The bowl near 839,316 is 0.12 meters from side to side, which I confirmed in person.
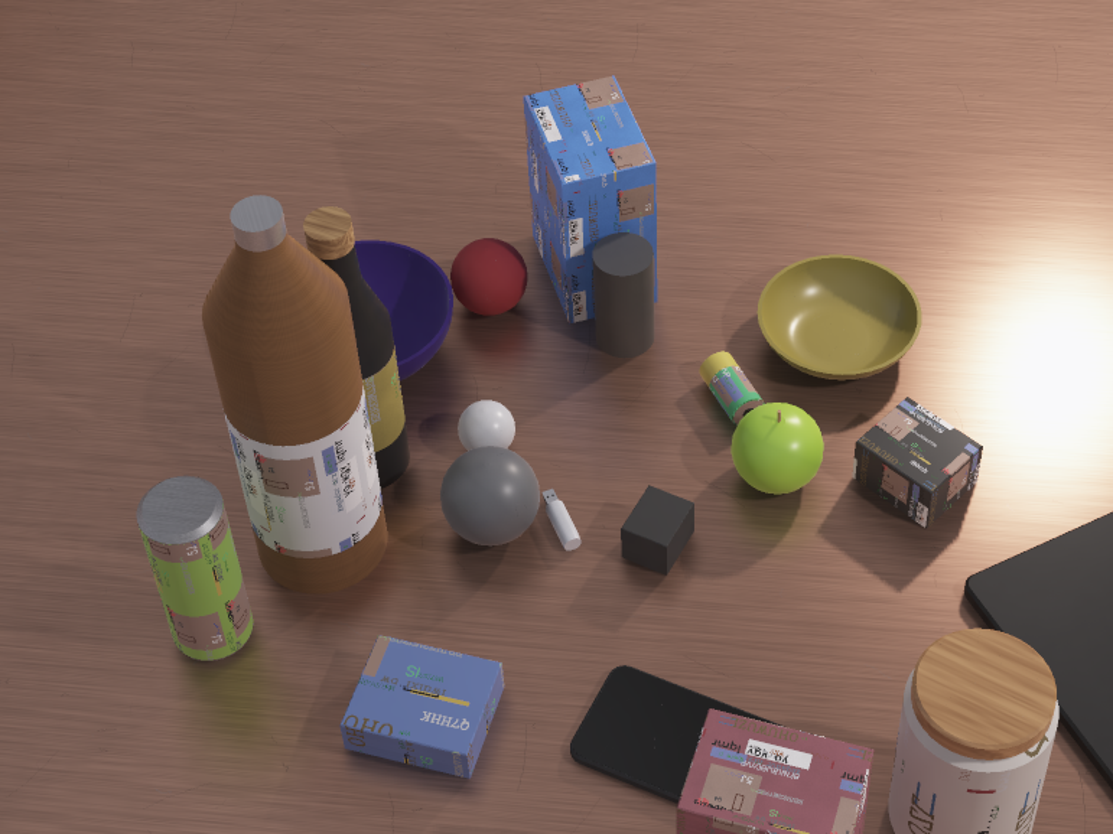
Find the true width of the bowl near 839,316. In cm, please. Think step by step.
Real size ≈ 12.0 cm (from the question)
There's nothing to calculate: the width is 12.0 cm.
